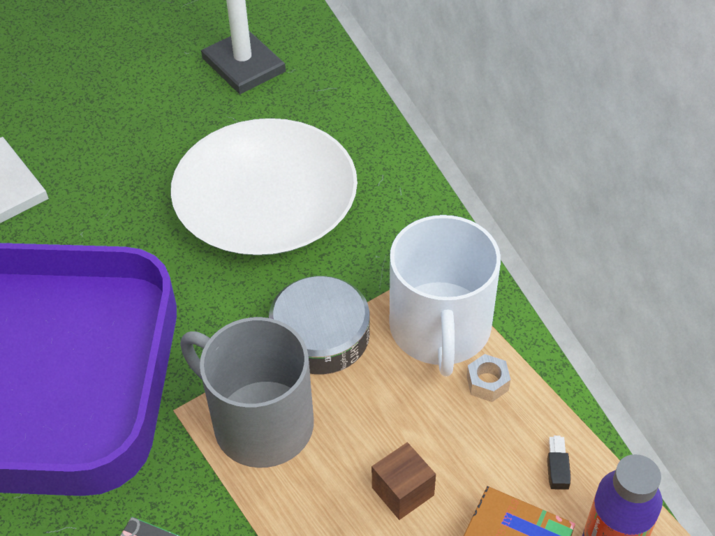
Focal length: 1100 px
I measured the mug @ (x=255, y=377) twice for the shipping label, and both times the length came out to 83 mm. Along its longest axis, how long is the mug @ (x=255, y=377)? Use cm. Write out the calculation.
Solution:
Real span ≈ 8.3 cm, as given
No estimate is needed, so the answer is 8.3 cm.
